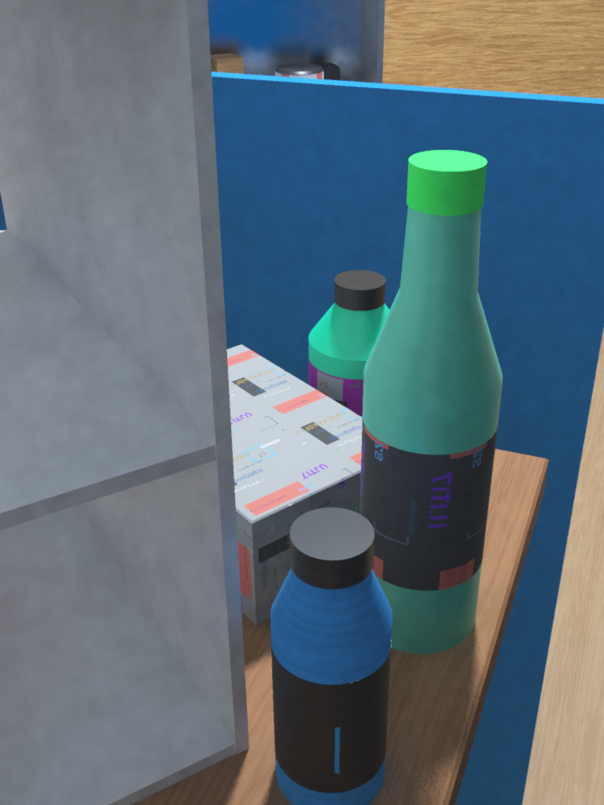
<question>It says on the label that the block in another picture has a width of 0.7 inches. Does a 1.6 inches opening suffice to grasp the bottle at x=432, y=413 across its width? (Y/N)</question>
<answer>N</answer>
